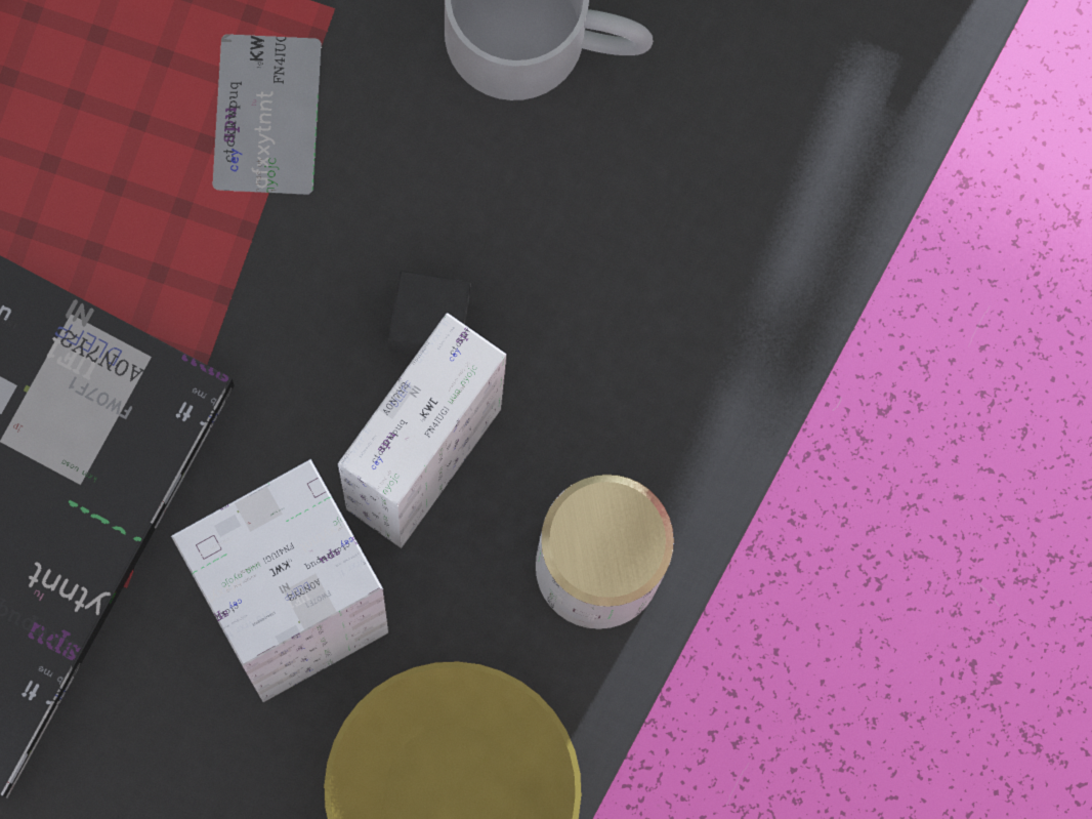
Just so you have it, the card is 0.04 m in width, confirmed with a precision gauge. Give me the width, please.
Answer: 0.04 m
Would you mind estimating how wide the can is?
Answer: 0.05 m
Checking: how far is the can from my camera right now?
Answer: 1.45 m
